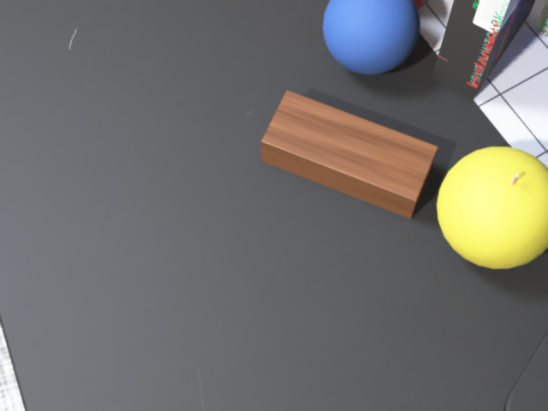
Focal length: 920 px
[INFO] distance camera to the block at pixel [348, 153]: 24 inches
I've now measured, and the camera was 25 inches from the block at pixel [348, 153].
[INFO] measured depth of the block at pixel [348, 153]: 25 inches
